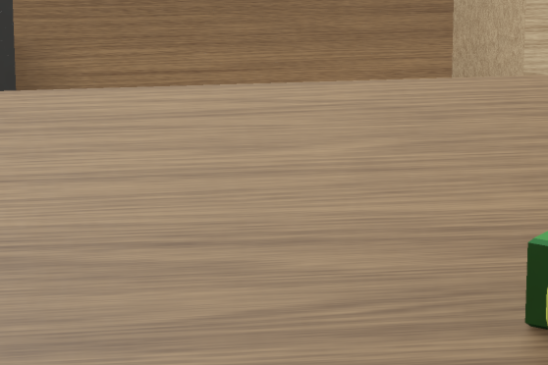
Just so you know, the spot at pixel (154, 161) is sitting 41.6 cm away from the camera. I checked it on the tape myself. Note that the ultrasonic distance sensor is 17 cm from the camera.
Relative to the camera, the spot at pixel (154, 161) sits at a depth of 41.6 cm.
